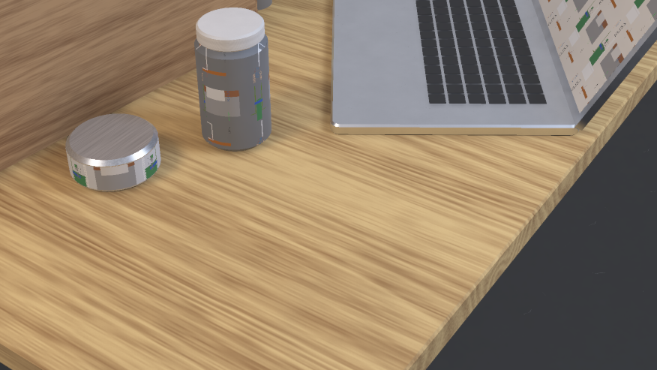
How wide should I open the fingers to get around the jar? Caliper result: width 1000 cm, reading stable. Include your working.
1000 cm can't be right, so I'll go by the picture.
Depth ≈ 90.9 cm
Edge pixels: (197, 81), (268, 78)
Apparent span = sqrt((268 - 197)^2 + (81 - 78)^2) = 71 px
Focal length ≈ 1000 px
Real span = depth * apparent span / focal length = 90.9 * 71 / 1000 = 6.5 cm
